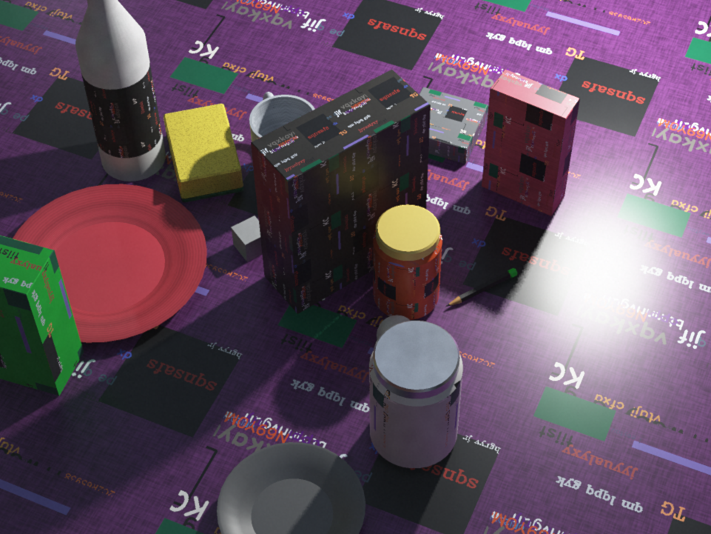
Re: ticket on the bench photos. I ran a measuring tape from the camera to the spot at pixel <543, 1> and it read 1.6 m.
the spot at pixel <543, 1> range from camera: 1.6 m.
